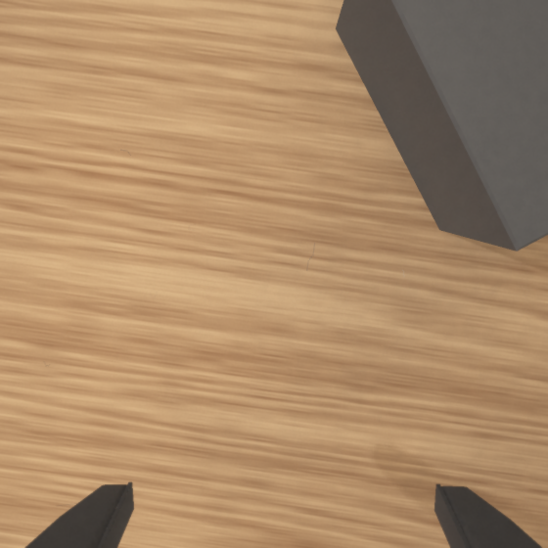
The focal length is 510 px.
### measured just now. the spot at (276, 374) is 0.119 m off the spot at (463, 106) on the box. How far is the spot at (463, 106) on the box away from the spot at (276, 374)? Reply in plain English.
It's 0.119 m.

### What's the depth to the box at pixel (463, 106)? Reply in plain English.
The depth is 0.117 m.

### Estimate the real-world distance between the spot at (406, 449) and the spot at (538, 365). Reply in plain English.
It comes to 0.059 m.

